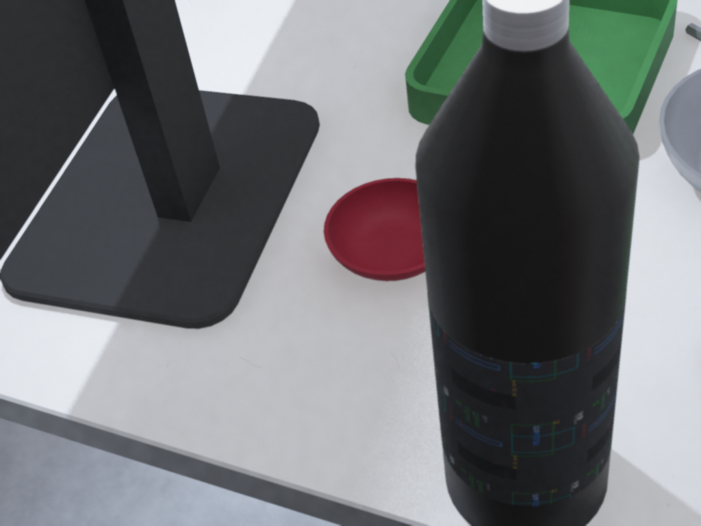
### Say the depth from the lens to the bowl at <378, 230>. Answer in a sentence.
Along the camera's viewing axis, the bowl at <378, 230> is 29.6 inches out.

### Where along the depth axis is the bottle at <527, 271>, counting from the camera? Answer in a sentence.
The camera sees the bottle at <527, 271> at a depth of 17.1 inches.

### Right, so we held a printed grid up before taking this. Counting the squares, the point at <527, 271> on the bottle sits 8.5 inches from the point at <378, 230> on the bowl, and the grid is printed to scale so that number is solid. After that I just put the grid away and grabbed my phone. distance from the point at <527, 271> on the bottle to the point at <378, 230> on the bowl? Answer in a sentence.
Measured in 3D, the distance from the point at <527, 271> on the bottle to the point at <378, 230> on the bowl is 8.5 inches.

